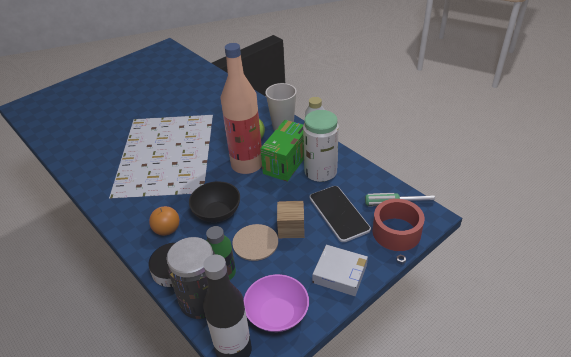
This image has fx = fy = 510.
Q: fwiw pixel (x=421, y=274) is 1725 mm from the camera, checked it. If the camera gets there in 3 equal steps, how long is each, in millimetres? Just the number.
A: 575
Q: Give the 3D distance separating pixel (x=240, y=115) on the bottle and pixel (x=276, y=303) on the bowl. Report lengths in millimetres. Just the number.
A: 399
